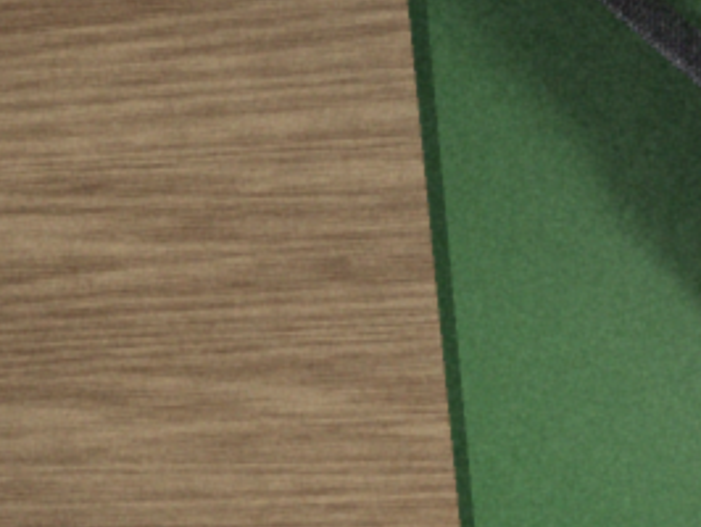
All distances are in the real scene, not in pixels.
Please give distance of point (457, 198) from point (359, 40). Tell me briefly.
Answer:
Straight-line distance, point (457, 198) to point (359, 40): 65.8 cm.
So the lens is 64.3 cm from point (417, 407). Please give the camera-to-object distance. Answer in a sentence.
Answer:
The distance from the camera to point (417, 407) is 64.3 cm.
